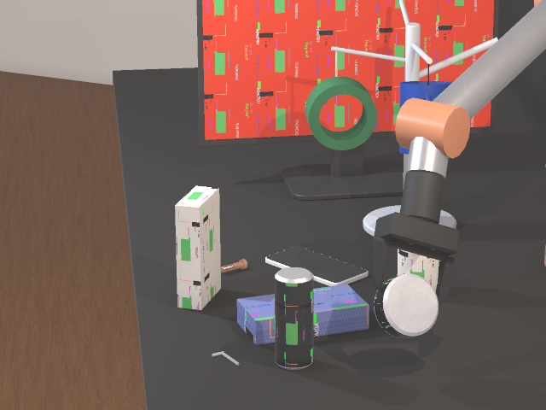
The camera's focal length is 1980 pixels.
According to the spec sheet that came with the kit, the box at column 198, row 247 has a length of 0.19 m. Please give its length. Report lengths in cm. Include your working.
Actual size = 19.0 cm (as stated)
There's nothing to calculate: the length is 19.0 cm.
